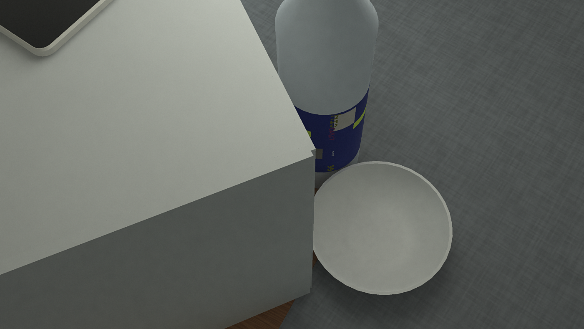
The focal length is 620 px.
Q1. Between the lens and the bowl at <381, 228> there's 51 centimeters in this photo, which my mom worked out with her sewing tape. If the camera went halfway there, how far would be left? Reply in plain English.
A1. That would be 25.5 centimeters.

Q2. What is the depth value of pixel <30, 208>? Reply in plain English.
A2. The depth is 28.3 centimeters.

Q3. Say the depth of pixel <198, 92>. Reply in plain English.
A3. That's 31.1 centimeters.

